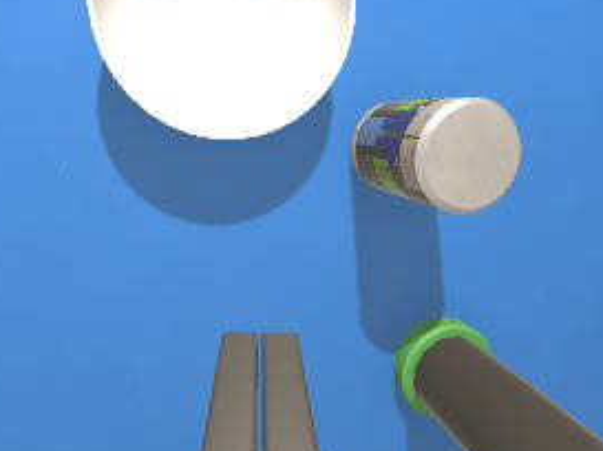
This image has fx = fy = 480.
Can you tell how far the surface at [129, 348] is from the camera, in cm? 38.7 centimetres.
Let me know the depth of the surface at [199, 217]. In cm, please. 38 centimetres.
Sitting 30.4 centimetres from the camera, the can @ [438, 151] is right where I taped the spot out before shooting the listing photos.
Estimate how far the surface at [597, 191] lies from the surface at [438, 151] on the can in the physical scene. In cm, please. 26.4 centimetres.
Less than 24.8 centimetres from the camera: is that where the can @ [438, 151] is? No.
